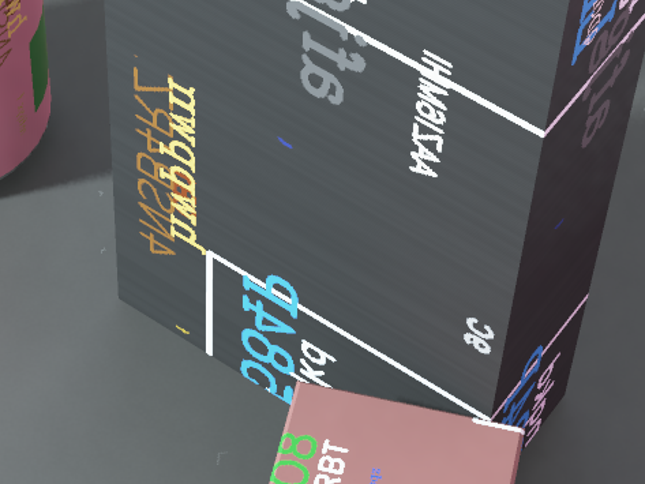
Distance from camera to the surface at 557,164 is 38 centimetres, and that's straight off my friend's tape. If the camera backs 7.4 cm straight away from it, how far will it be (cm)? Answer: 45.4 cm
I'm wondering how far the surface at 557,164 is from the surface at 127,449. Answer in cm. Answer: around 13.2 cm
